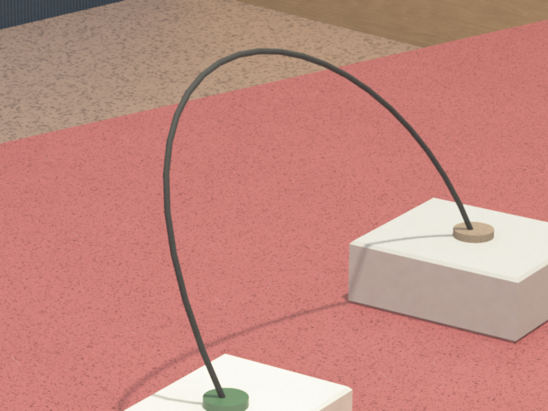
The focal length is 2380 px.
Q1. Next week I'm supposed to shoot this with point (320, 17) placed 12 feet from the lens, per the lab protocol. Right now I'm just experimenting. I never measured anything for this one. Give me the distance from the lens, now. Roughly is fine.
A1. 16 feet.

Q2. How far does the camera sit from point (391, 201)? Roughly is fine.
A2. 6 feet.

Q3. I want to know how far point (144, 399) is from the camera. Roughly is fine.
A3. 4 feet.

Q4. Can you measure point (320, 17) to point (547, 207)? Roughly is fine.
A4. 11 feet.

